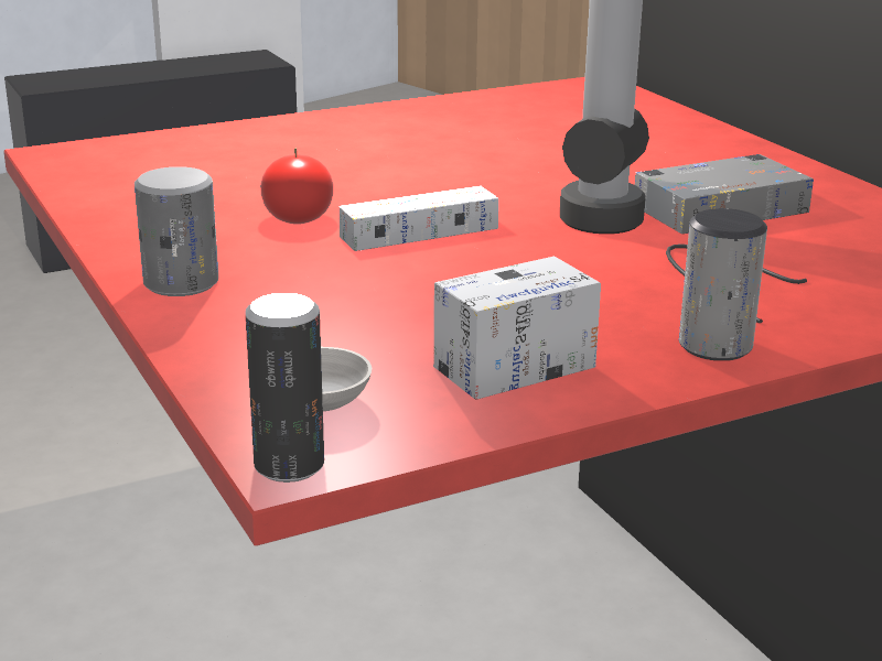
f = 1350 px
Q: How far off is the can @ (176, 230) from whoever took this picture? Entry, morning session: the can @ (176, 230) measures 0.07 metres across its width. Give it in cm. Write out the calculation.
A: Physical size = 7.0 cm (from the question)
Endpoints: (139, 234), (215, 228)
Size in the image = √((215 − 139)² + (234 − 228)²) = 76 px
Distance = focal length × physical size ÷ size in the image = 1350 × 7.0 ÷ 76 = 124.3 cm
